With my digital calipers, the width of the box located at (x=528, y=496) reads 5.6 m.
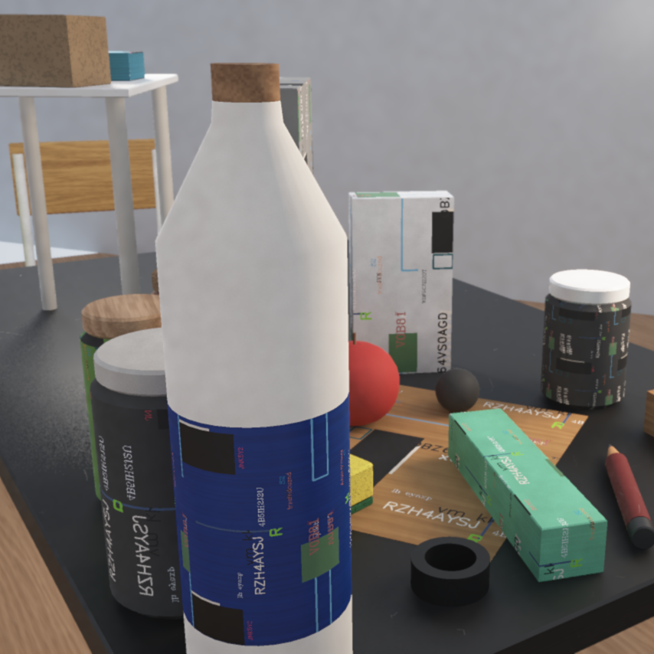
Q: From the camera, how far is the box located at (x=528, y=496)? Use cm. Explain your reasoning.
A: 5.6 m can't be right, so I'll go by the picture.
Real span ≈ 5.6 cm
Edges: (492, 516), (558, 469)
Span in the image = √((558 − 492)² + (516 − 469)²) = 81 px
Focal length ≈ 930 px
Distance = focal length × real span ÷ span in the image = 930 × 5.6 ÷ 81 = 64.3 cm
